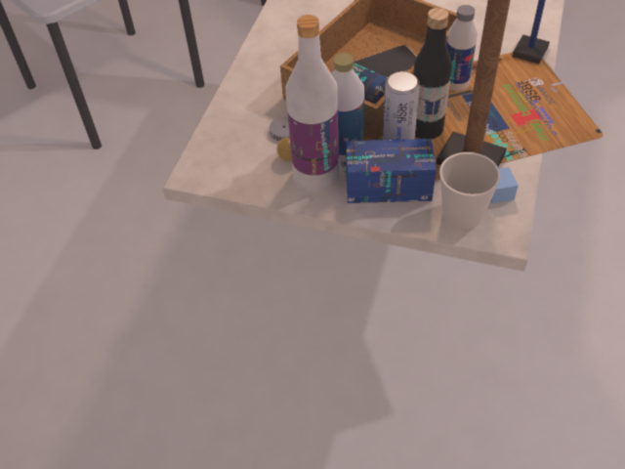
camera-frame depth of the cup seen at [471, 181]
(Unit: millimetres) 1161
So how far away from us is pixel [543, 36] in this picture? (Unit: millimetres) 1445
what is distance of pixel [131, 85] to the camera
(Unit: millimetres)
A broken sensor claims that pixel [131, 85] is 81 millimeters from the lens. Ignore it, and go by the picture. 2347
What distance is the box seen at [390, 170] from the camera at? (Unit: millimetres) 1140
